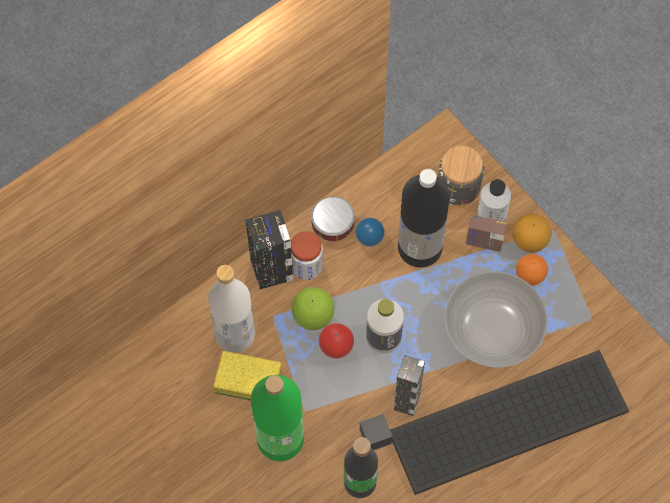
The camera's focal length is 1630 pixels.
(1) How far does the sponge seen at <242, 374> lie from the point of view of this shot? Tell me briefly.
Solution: Somewhere near 3.06m.
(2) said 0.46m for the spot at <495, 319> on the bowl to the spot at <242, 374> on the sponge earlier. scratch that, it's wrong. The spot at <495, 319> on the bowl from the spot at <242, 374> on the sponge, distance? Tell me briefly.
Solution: Somewhere around 0.5m.
